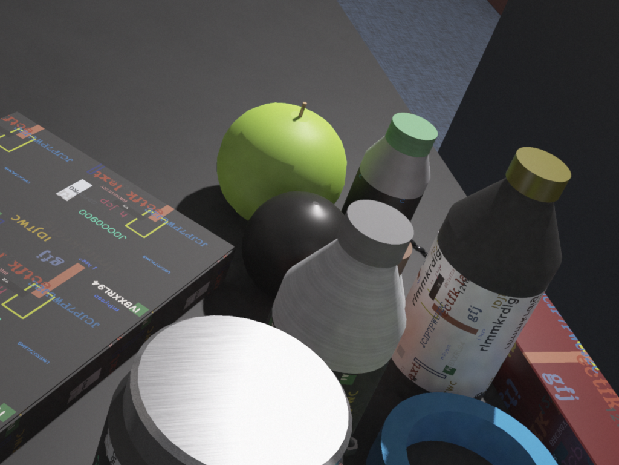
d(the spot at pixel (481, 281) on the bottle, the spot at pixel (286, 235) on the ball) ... 115 millimeters
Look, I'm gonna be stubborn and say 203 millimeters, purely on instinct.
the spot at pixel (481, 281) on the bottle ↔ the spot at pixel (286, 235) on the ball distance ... 115 millimeters
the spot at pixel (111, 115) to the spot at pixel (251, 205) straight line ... 149 millimeters
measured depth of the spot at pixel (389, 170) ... 629 millimeters
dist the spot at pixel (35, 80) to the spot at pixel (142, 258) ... 226 millimeters
